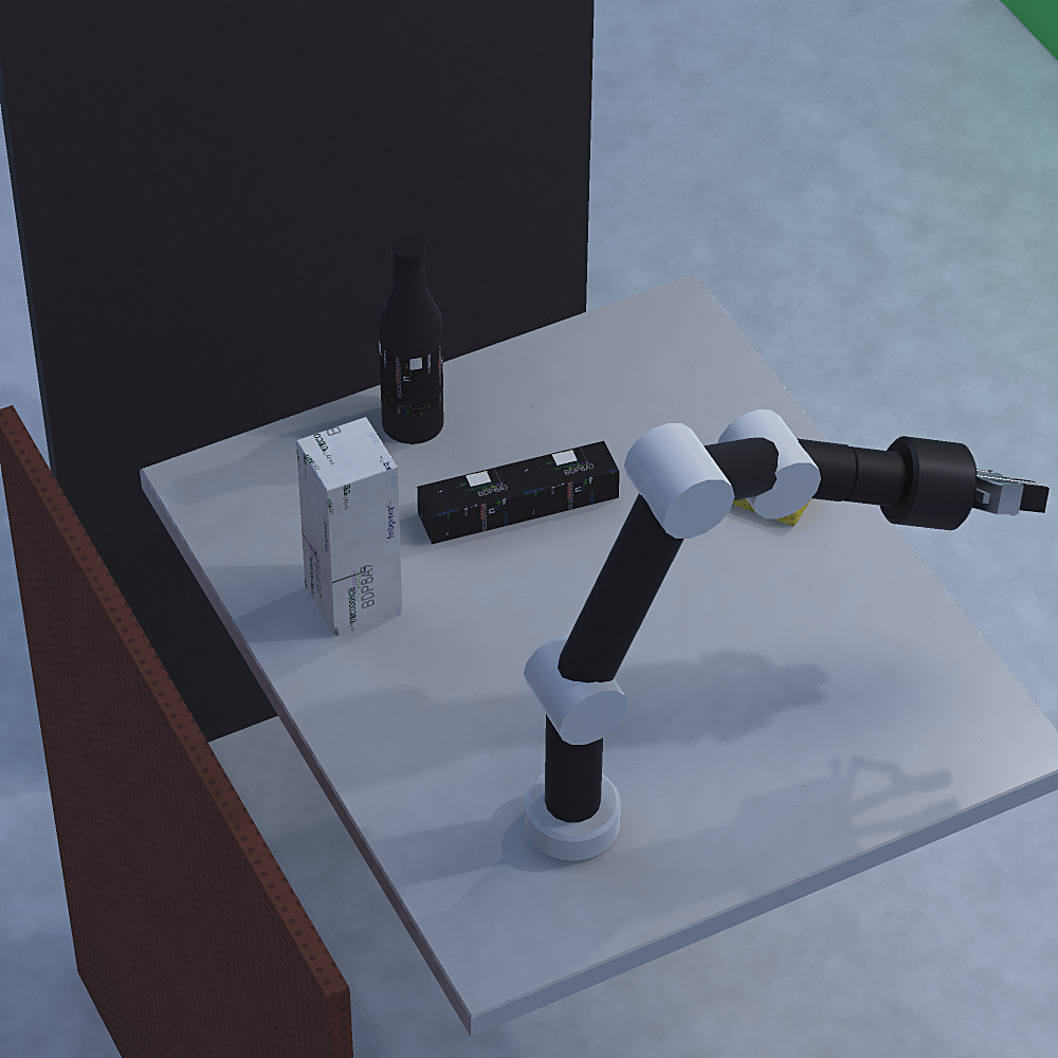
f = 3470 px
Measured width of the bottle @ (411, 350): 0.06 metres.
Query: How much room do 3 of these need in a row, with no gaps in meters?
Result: 0.18 metres
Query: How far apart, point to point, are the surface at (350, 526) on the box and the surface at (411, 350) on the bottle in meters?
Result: ~0.25 metres
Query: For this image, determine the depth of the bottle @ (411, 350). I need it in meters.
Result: ~3.33 metres
